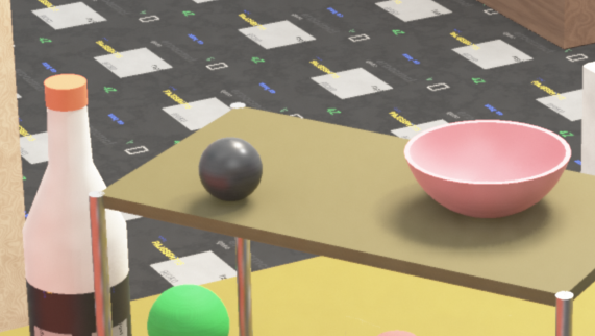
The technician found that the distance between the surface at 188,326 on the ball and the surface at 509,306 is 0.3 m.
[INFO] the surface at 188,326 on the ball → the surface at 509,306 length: 0.3 m
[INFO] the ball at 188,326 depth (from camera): 2.3 m
